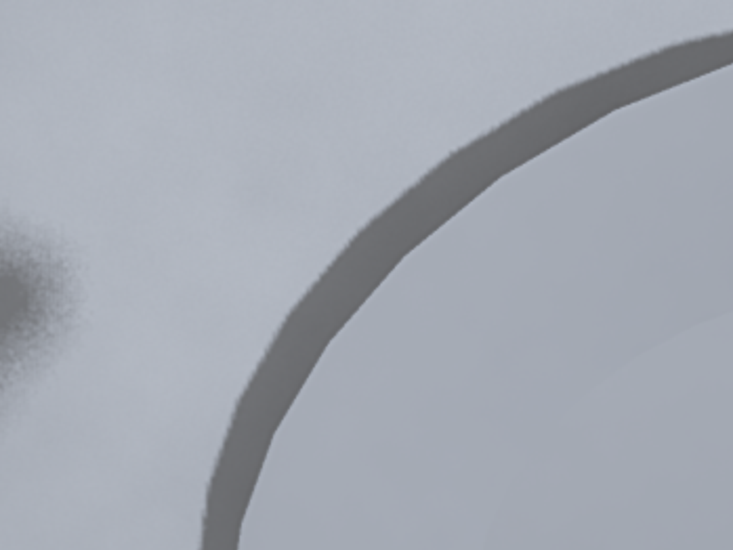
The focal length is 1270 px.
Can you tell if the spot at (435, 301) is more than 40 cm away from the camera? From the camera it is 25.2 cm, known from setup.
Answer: No.
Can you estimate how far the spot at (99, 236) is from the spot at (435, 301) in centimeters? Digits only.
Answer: 6.9
